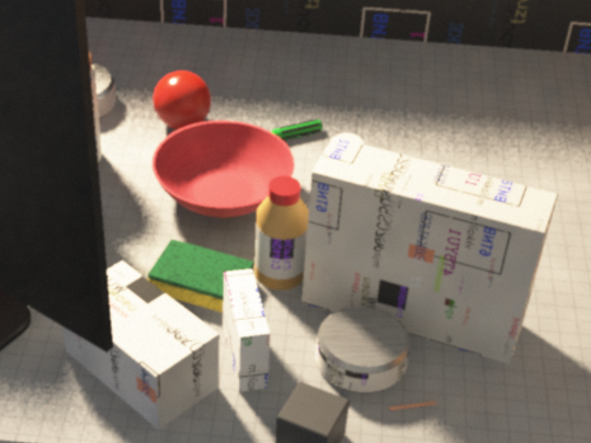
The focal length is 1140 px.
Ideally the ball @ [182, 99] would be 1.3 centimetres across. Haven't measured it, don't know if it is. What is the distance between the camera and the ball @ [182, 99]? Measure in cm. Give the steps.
Actual size ~ 6.3 cm
Edge pixels: (154, 100), (210, 100)
Apparent size = 210 - 154 = 56 px
Distance = focal length * actual size / apparent size = 1140 * 6.3 / 56 = 128.2 cm
